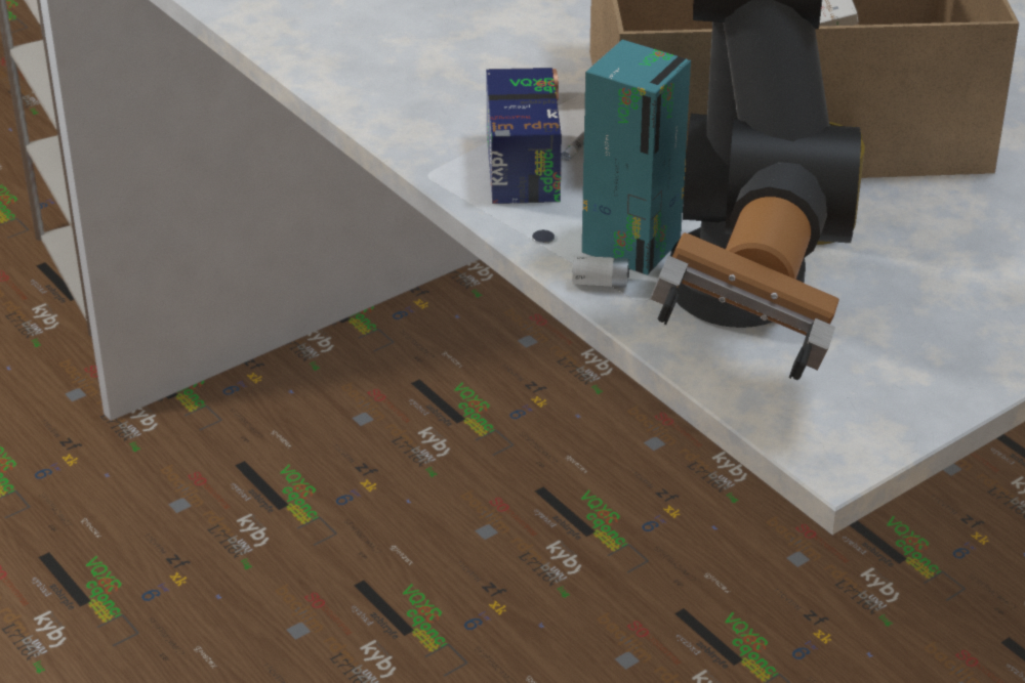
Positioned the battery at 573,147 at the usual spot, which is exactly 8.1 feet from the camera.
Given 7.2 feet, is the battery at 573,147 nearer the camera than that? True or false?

false

